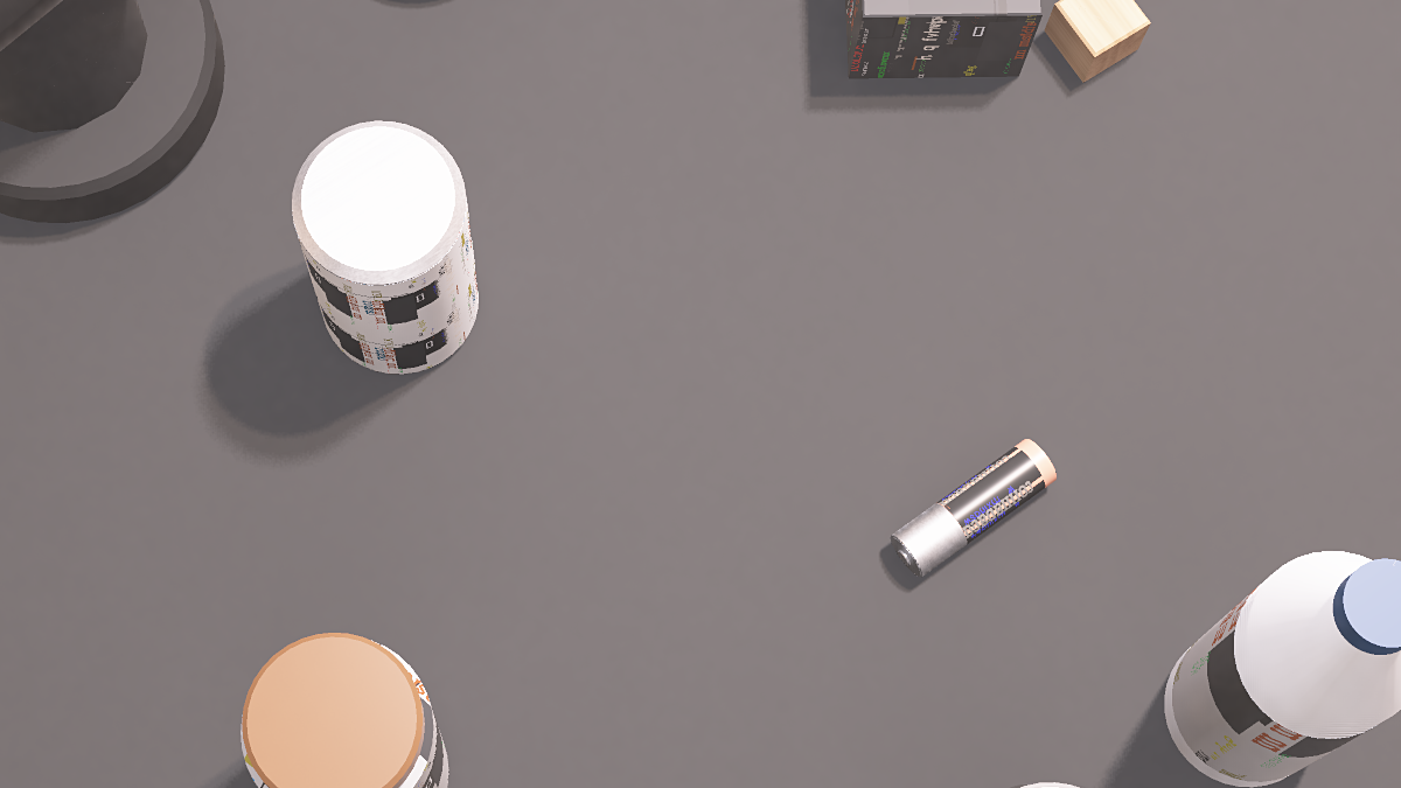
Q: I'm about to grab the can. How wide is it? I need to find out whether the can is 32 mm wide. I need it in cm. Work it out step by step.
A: Distance from the camera ≈ 99.3 cm
Edges: (310, 272), (468, 222)
Span in pixels = √((468 − 310)² + (272 − 222)²) = 166 px
Focal length ≈ 2630 px
Physical span = distance from the camera × span in pixels ÷ focal length = 99.3 × 166 ÷ 2630 = 6.3 cm
